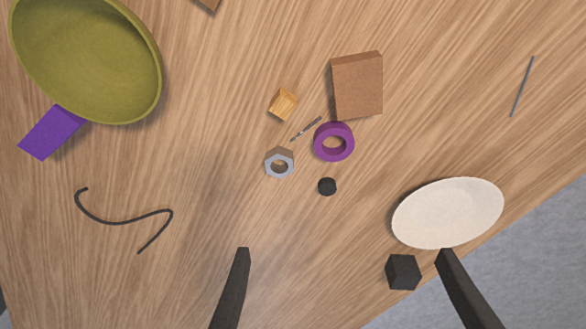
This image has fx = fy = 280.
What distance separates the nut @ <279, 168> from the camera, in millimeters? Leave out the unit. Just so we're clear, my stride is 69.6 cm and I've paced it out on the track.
406

